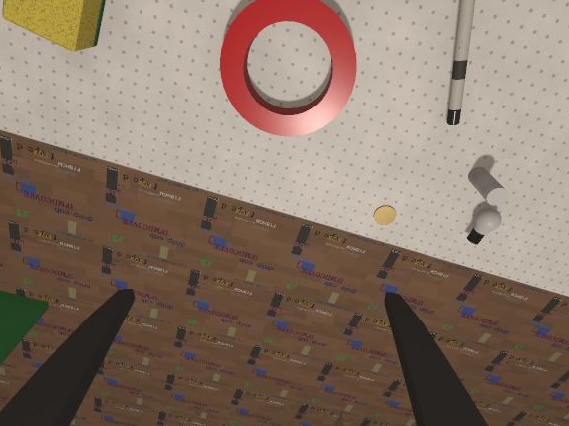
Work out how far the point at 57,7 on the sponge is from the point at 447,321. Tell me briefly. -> Roughly 159.2 cm in a straight line.
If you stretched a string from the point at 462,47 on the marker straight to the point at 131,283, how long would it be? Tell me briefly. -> Straight line: 146.5 cm.
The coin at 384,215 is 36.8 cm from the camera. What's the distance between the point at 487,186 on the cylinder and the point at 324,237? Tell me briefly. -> I get 89.2 cm.
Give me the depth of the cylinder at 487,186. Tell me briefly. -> 30.9 cm from the camera.
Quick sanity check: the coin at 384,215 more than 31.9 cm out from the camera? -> Yes.
